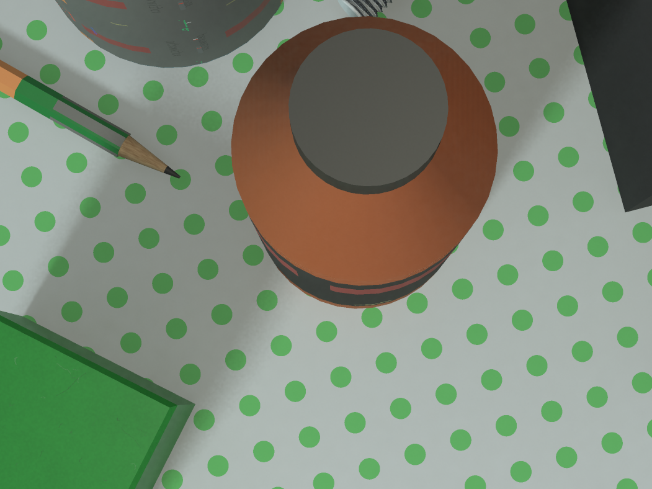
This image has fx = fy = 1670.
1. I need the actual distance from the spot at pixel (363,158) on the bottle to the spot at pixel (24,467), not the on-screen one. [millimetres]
I'd say 154 mm.
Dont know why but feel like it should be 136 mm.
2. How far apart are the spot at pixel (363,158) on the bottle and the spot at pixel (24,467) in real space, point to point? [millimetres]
154 mm
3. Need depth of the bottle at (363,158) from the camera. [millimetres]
Looks like 313 mm.
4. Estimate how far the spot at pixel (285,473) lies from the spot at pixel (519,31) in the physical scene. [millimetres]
roughly 144 mm
